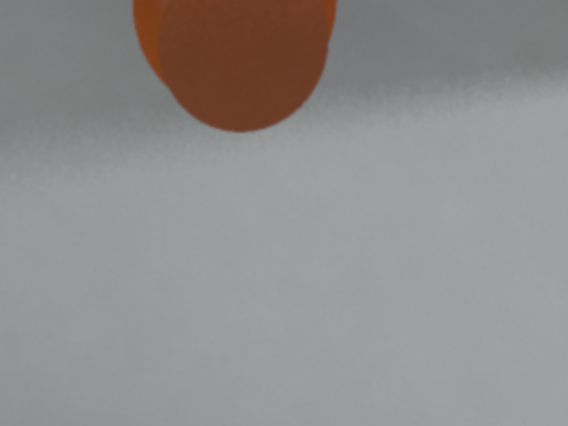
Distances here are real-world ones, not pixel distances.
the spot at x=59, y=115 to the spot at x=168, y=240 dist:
9.2 centimeters
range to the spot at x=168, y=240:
28.2 centimeters
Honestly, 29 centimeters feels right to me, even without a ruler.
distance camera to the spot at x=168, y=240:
28.2 centimeters
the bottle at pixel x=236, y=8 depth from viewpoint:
8.4 centimeters
